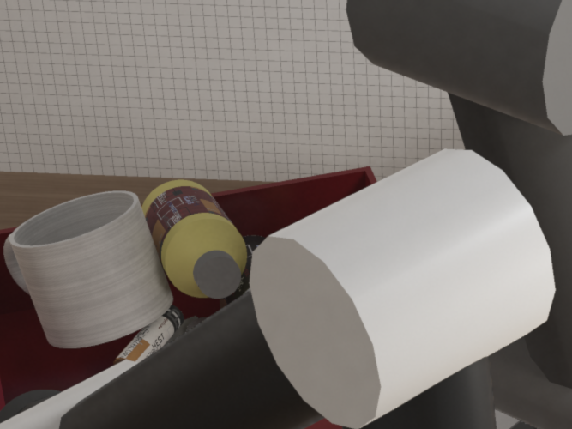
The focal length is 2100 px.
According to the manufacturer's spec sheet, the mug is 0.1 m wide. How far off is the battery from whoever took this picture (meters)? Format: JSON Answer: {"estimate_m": 1.57}
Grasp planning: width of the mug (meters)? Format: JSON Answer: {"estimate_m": 0.1}
